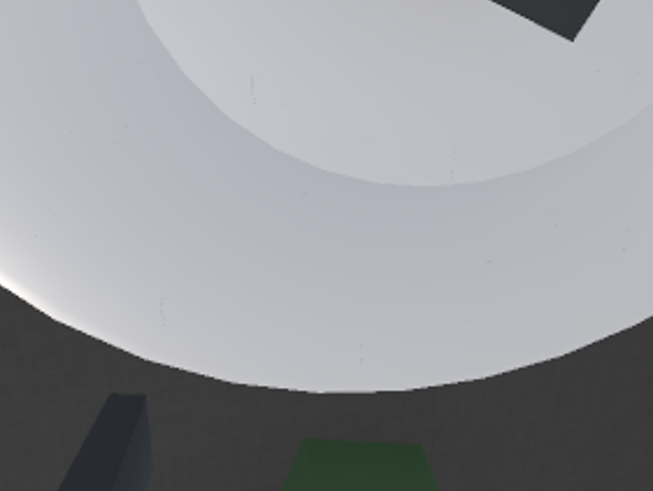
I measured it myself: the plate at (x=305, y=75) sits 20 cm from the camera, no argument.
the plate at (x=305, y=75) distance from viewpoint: 20 cm
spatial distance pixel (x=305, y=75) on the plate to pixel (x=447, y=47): 3.6 cm
